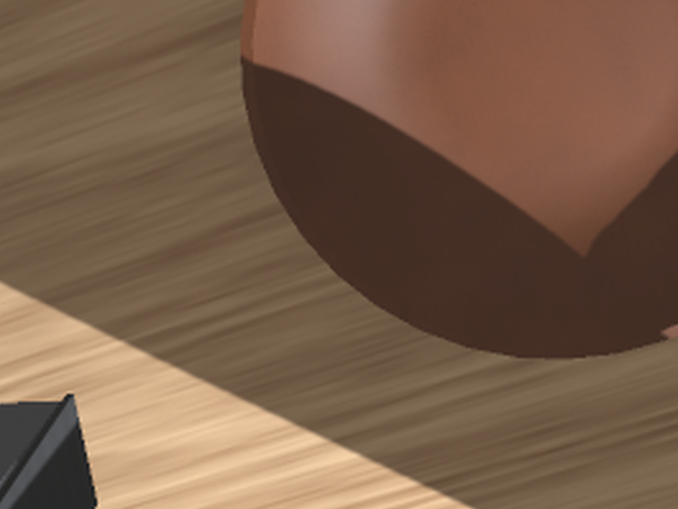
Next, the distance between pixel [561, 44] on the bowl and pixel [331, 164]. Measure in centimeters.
7 cm
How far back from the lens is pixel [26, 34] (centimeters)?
27 cm
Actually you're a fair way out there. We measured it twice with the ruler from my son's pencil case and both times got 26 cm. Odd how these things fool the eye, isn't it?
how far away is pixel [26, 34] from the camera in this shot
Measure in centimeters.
26 cm
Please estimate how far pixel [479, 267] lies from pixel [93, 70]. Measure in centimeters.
11 cm
